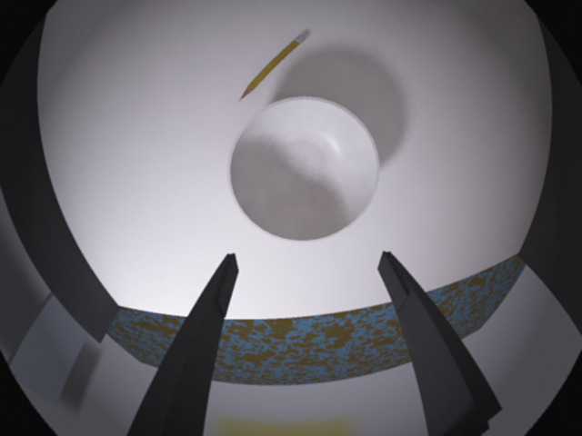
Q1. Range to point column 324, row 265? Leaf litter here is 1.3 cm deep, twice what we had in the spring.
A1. ~31.4 cm

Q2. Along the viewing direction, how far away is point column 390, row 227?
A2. ~28.2 cm

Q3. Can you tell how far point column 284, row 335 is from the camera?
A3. ~188.3 cm

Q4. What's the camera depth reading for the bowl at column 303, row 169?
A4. ~23.5 cm

